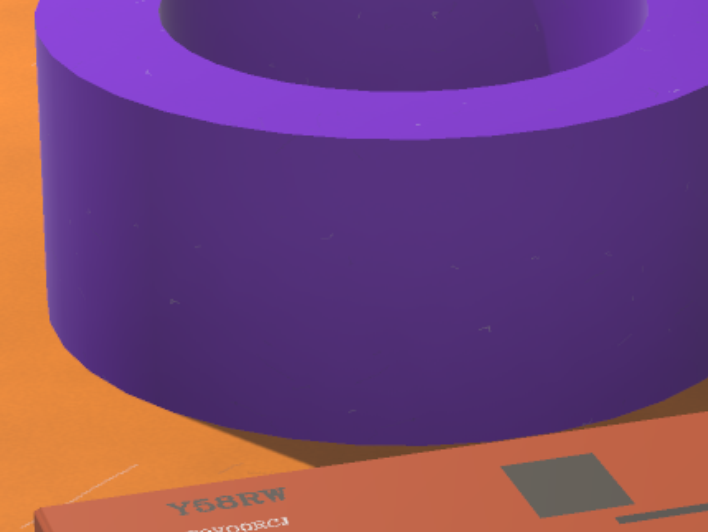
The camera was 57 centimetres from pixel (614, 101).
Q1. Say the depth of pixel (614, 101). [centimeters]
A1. 57 centimetres

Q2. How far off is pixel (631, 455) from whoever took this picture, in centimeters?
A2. 47.9 centimetres

